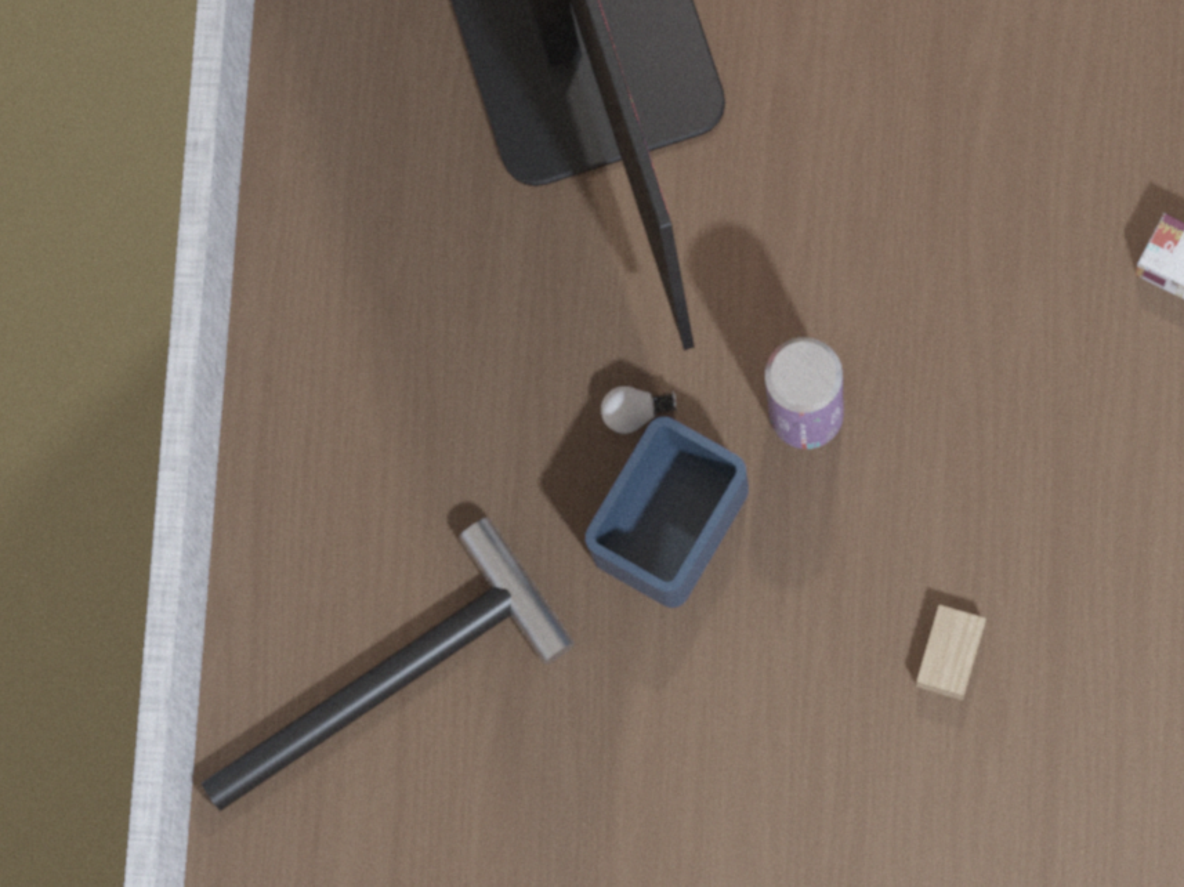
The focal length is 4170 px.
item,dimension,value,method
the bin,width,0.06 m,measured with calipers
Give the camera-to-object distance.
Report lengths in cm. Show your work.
True span ≈ 6.0 cm (given)
Edge pixels: (617, 482), (720, 542)
Span in pixels = sqrt((720 - 617)^2 + (542 - 482)^2) = 119 px
Depth = focal length * true span / span in pixels = 4170 * 6.0 / 119 = 210.3 cm
